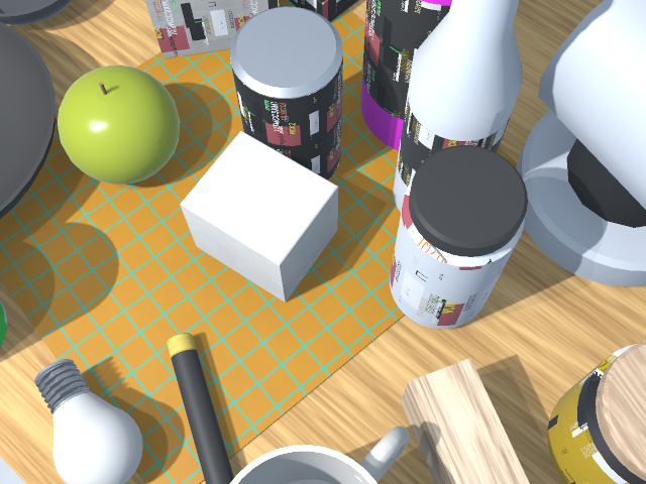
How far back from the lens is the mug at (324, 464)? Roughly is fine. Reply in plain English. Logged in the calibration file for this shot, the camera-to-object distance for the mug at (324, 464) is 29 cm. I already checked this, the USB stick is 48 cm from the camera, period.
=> No need to estimate: it's 29 cm.
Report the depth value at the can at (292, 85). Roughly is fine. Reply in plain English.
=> 32 cm.
